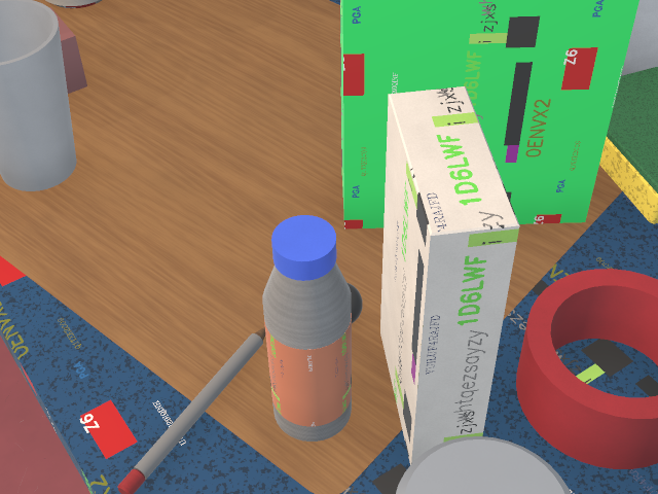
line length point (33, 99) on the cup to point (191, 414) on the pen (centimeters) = 23.1
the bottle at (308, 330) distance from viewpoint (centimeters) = 46.9
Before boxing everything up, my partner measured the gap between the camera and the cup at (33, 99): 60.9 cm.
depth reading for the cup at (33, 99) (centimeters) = 60.9
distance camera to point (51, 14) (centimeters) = 61.6
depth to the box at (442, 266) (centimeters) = 40.2
